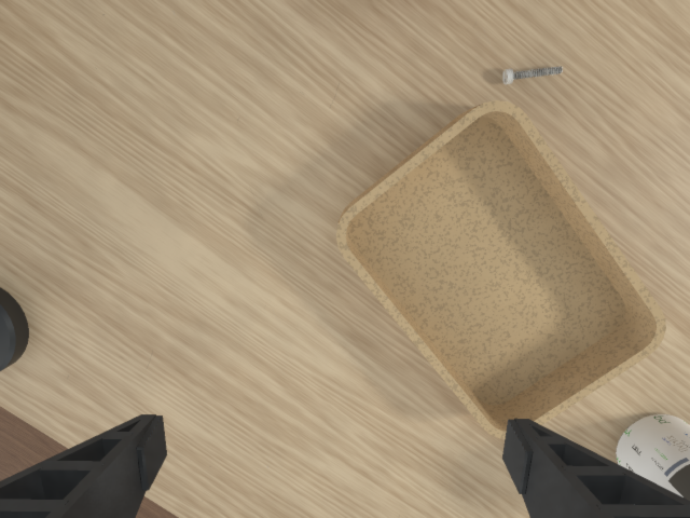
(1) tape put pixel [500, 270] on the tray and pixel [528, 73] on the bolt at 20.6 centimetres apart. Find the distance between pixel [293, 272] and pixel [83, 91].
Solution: The direct distance between pixel [293, 272] and pixel [83, 91] works out to 29.5 centimetres.
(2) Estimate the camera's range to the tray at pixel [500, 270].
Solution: The camera sees the tray at pixel [500, 270] at a depth of 50.8 centimetres.
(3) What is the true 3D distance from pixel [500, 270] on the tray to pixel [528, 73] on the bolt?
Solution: In the real scene, pixel [500, 270] on the tray and pixel [528, 73] on the bolt are separated by 20.6 centimetres, point to point.
